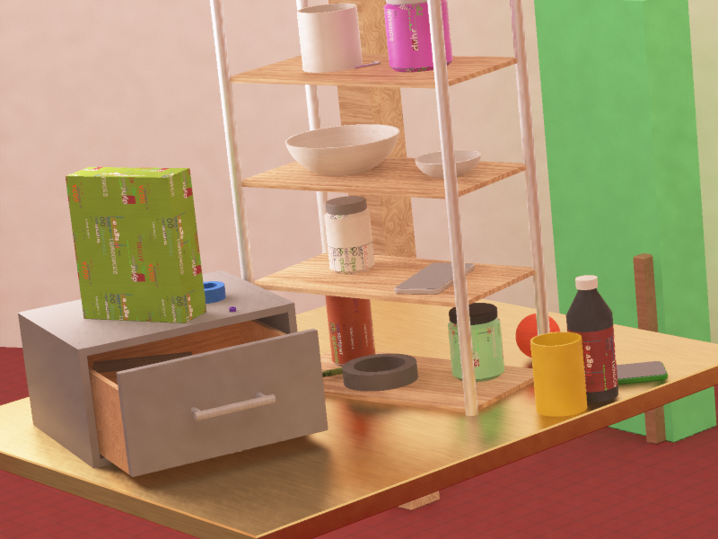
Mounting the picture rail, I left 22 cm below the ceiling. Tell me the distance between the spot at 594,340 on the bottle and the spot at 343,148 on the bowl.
Around 44 cm
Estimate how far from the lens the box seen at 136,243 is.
Around 336 cm
